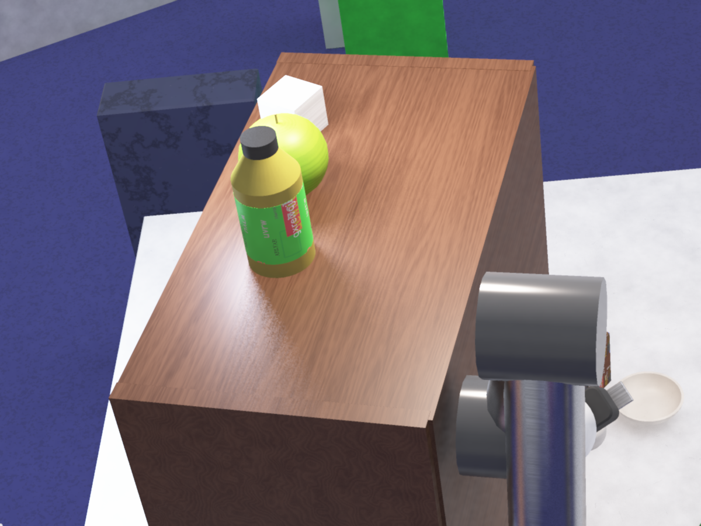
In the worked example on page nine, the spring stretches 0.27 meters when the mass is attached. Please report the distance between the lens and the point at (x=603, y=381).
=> approximately 1.93 meters
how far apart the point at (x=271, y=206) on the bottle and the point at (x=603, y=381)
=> approximately 0.72 meters
